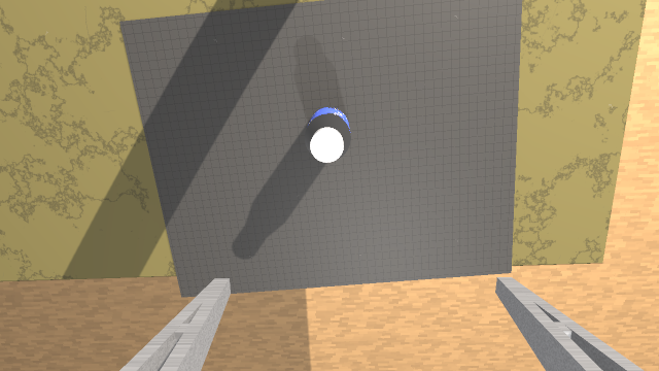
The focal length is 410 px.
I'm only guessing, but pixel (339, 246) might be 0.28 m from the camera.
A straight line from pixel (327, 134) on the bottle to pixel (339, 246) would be 0.21 m long.
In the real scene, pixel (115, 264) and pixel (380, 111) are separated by 0.4 m, point to point.
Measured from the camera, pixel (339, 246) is 0.53 m away.
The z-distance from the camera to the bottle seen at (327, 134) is 0.36 m.
